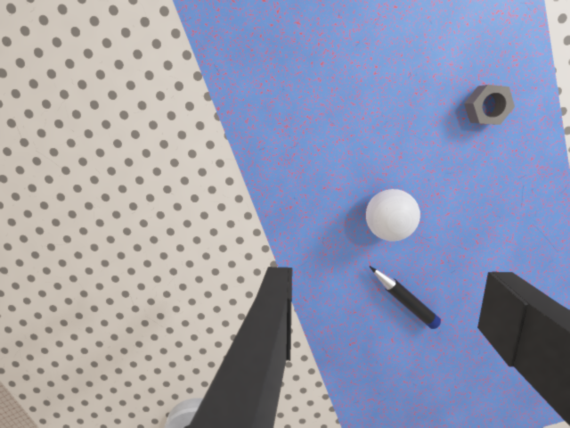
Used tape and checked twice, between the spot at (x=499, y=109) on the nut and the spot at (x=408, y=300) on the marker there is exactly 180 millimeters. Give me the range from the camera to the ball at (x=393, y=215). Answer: Around 286 millimeters.
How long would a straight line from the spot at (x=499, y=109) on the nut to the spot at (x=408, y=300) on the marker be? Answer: 180 millimeters.
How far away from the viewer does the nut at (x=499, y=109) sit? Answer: Around 299 millimeters.
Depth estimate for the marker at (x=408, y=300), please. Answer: Around 338 millimeters.
